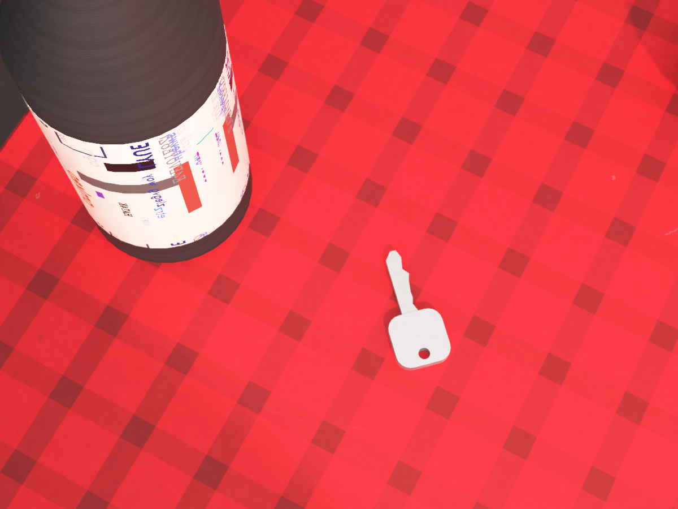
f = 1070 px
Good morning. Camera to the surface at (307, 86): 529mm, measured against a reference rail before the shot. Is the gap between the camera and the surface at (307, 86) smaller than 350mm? No.
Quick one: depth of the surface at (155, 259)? 493mm.
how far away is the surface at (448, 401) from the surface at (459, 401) 5mm.
